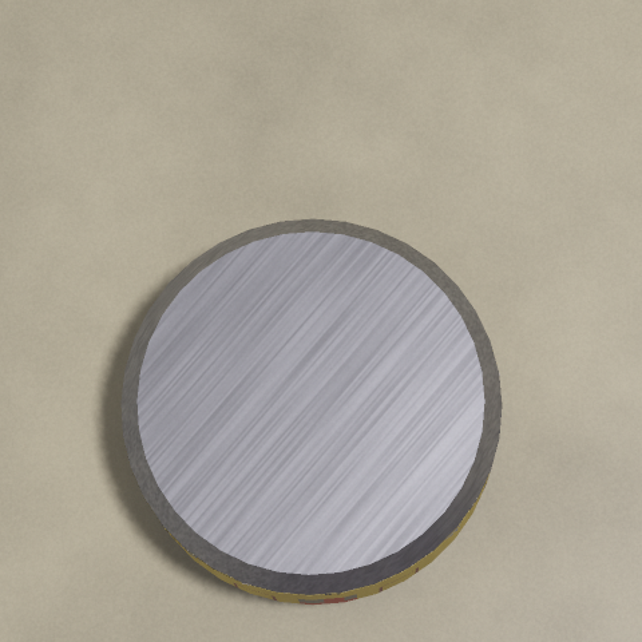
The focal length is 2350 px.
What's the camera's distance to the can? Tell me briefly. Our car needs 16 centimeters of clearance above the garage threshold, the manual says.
The can is at a depth of 52 centimeters.
